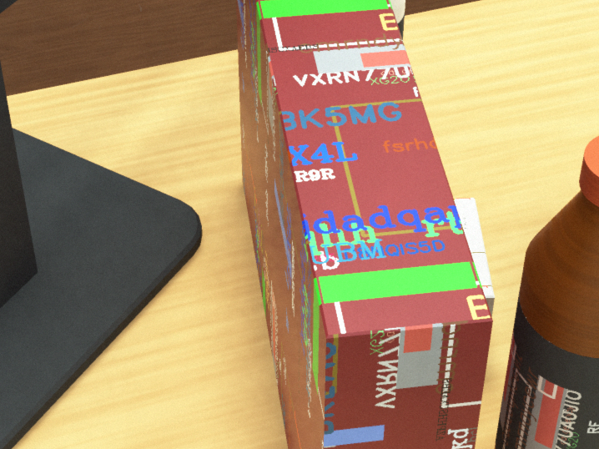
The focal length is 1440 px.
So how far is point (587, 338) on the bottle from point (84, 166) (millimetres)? roughly 335 mm
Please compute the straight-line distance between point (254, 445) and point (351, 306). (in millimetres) roughly 202 mm
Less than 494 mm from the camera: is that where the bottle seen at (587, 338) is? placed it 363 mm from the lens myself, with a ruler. yes
